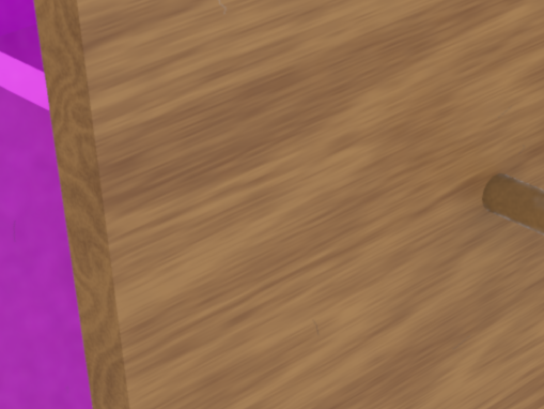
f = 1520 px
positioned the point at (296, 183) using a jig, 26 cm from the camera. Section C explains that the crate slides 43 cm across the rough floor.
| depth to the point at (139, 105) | 23 cm. |
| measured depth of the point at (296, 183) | 26 cm. |
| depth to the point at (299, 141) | 26 cm. |
